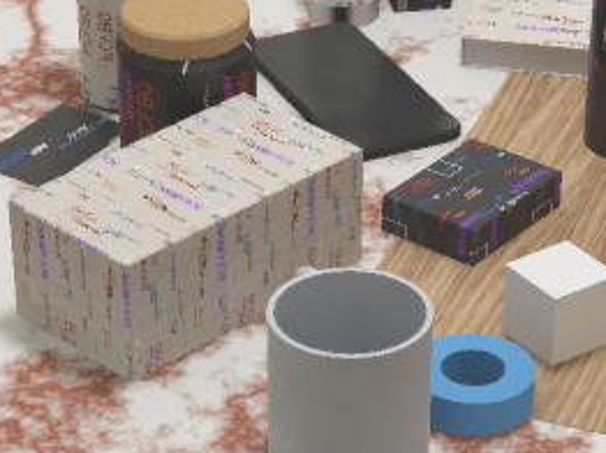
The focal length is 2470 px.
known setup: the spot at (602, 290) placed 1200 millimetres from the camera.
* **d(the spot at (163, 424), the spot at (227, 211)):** 111 millimetres.
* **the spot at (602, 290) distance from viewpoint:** 1200 millimetres.
